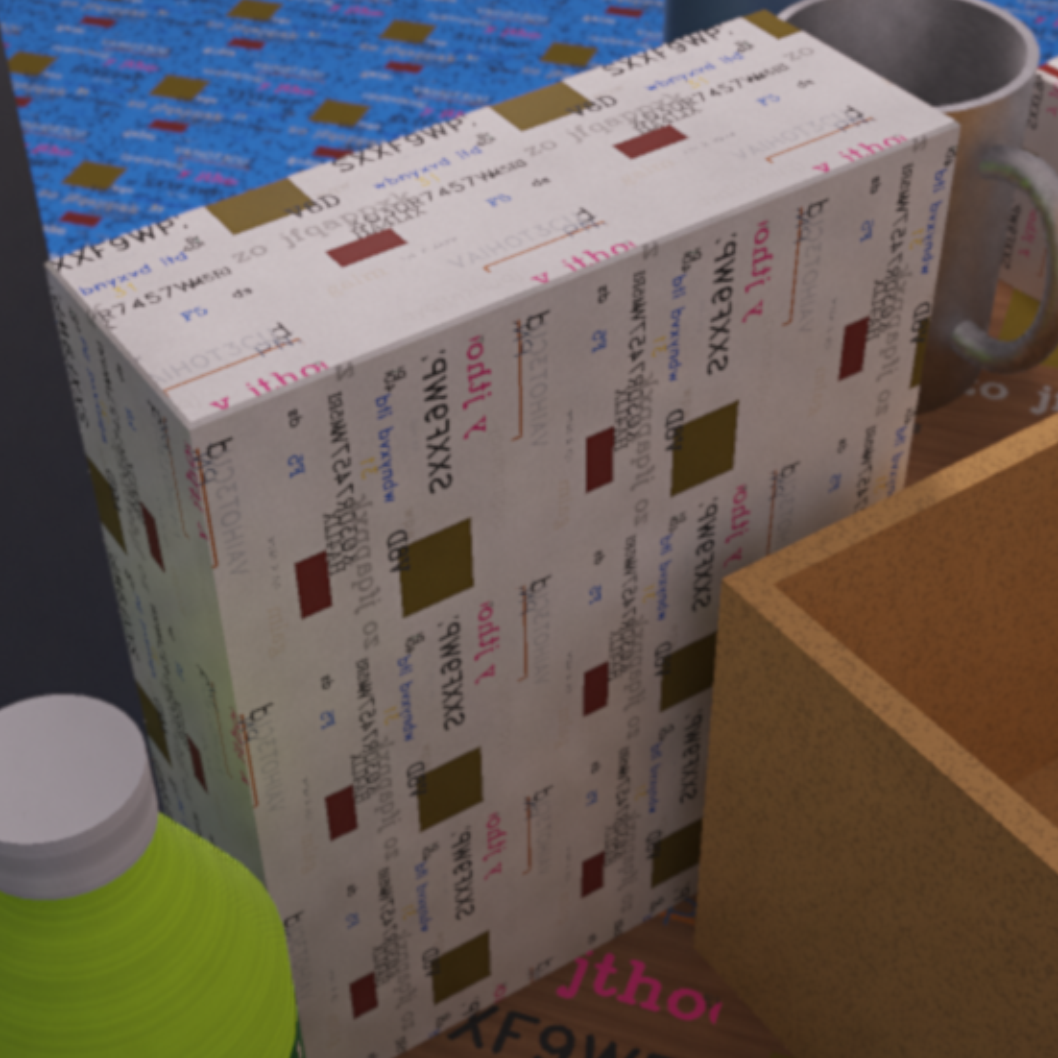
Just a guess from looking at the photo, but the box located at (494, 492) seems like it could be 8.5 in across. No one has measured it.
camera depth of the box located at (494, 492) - 13.8 in
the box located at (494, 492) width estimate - 6.8 in
